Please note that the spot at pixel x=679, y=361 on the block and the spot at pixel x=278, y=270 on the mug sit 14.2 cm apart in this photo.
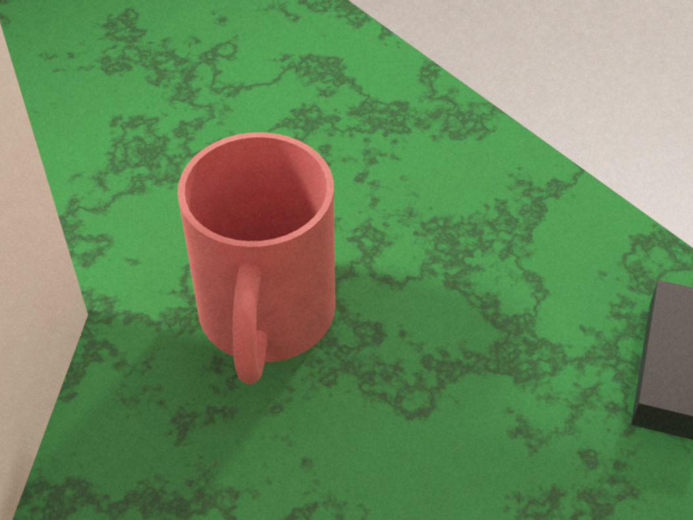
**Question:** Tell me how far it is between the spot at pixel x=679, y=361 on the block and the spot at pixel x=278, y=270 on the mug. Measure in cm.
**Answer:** 14.2 cm

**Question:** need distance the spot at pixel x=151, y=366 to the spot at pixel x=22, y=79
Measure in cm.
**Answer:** approx. 16.6 cm

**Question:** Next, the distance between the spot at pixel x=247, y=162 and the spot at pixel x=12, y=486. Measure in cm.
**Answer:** approx. 13.1 cm

